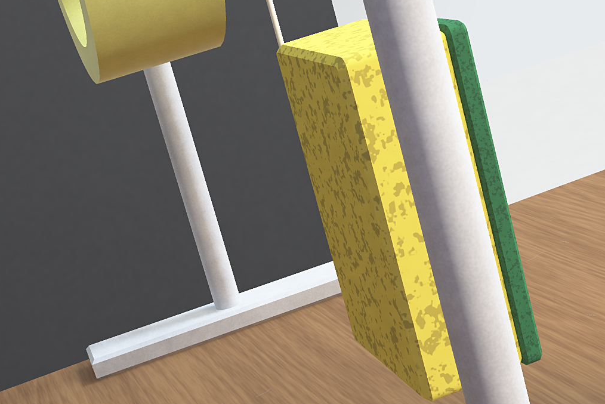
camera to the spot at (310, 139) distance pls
38.9 cm
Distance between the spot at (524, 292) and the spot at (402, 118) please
10.1 cm
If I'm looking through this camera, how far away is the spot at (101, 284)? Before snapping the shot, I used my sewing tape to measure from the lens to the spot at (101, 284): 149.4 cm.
149.4 cm
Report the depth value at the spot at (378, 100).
34 cm
